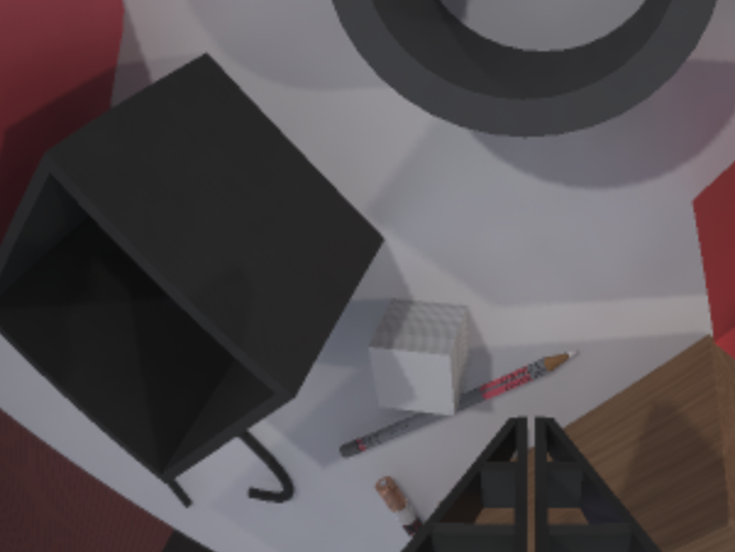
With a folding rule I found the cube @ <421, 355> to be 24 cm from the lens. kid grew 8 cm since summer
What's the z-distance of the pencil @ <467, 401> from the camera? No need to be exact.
about 28 cm
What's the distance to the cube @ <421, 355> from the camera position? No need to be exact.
24 cm
